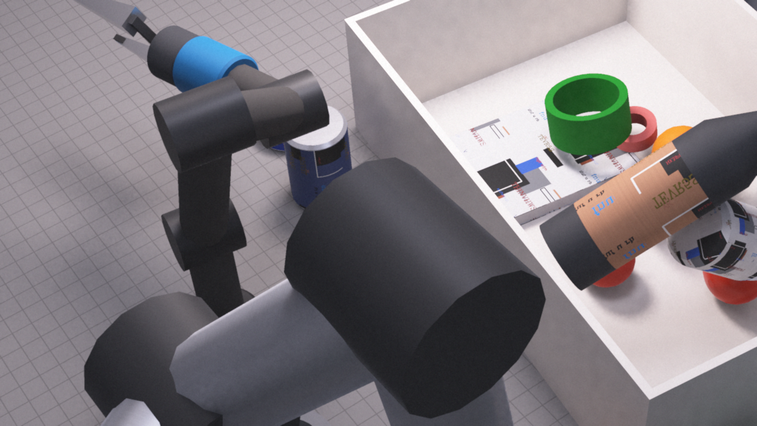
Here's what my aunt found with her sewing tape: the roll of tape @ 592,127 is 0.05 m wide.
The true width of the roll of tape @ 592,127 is 0.05 m.
